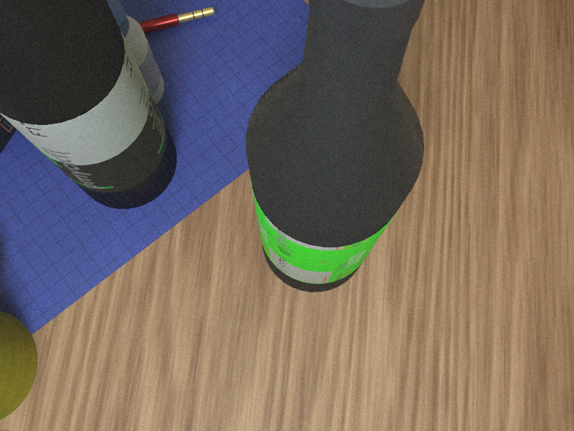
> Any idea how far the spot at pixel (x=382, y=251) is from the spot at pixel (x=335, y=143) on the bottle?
23.6 centimeters
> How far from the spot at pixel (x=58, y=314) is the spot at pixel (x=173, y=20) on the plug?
24.2 centimeters
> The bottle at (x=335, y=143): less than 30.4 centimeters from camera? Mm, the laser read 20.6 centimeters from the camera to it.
yes
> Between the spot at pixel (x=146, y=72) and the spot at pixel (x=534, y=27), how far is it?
31.9 centimeters
